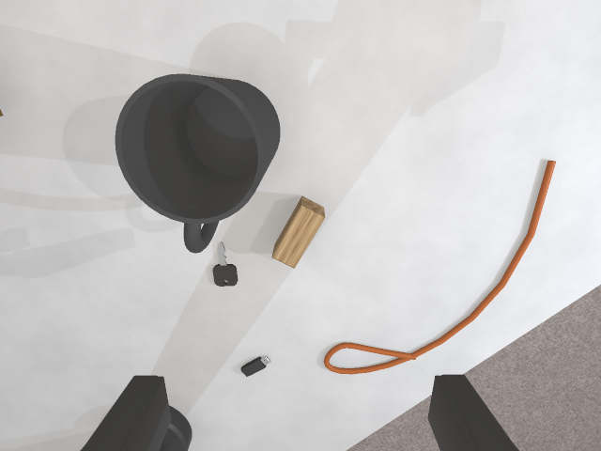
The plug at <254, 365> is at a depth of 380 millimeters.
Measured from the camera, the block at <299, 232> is 297 millimeters away.
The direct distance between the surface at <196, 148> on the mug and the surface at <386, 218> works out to 177 millimeters.
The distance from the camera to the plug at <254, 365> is 380 millimeters.
